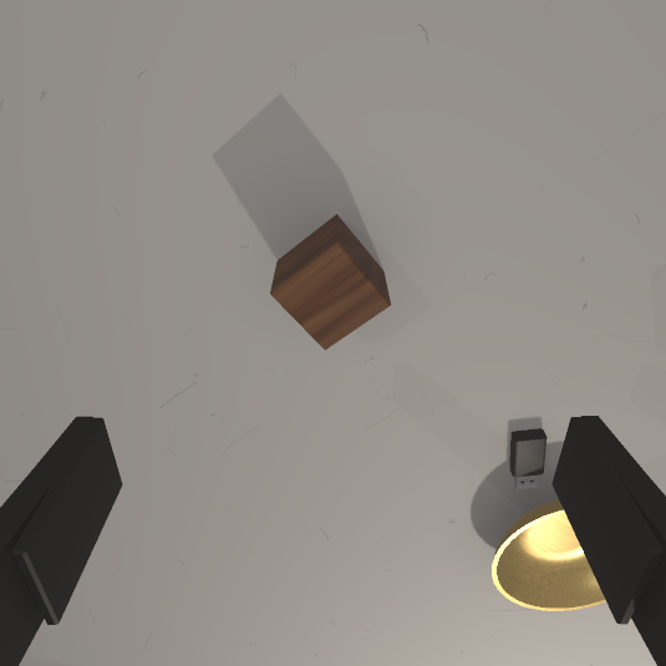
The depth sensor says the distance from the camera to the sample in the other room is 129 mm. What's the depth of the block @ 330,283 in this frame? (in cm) 20.5 cm.
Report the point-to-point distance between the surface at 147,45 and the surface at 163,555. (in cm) About 29.5 cm.
